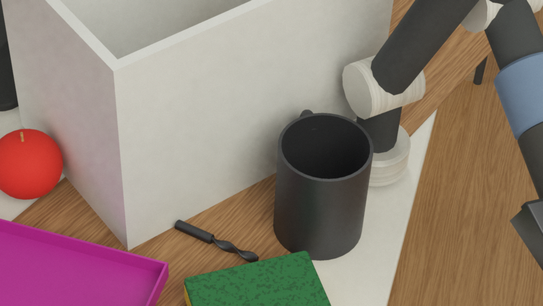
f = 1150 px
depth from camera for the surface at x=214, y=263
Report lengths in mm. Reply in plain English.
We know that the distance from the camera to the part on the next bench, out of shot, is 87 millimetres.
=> The distance from the camera to the surface at x=214, y=263 is 1048 millimetres.
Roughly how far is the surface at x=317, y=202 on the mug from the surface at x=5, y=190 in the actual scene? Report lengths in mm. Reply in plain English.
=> The segment joining the surface at x=317, y=202 on the mug and the surface at x=5, y=190 has a length of 293 millimetres.
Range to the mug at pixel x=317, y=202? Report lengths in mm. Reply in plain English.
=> The camera sees the mug at pixel x=317, y=202 at a depth of 998 millimetres.
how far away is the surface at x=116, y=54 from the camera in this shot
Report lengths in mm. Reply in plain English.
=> The depth at the surface at x=116, y=54 is 1172 millimetres.
